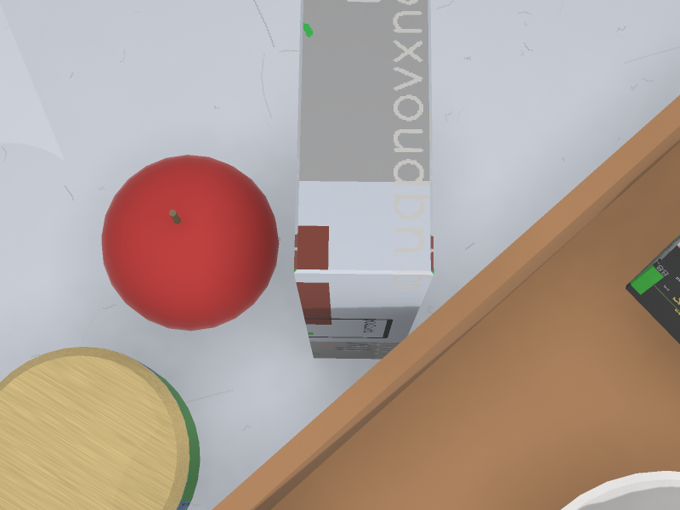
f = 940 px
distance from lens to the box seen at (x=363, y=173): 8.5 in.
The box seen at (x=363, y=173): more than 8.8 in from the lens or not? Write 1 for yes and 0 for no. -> 0
